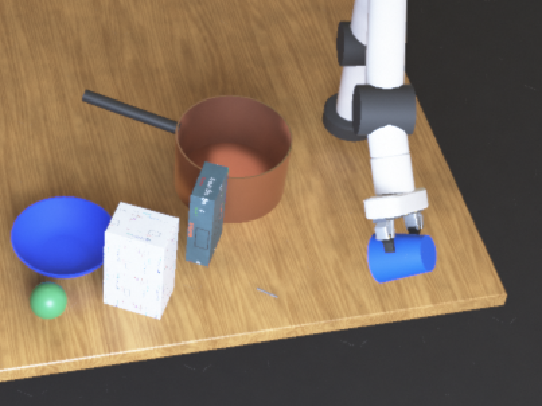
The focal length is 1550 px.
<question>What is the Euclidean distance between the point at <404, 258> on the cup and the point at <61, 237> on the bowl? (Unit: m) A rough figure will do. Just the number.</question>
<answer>0.6</answer>
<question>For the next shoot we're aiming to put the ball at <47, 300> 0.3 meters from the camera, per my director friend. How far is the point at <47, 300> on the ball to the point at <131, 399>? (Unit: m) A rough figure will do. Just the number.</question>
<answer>0.8</answer>
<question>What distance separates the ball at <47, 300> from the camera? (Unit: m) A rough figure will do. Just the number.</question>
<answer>2.4</answer>
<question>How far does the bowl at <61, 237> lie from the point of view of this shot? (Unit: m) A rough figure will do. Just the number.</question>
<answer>2.6</answer>
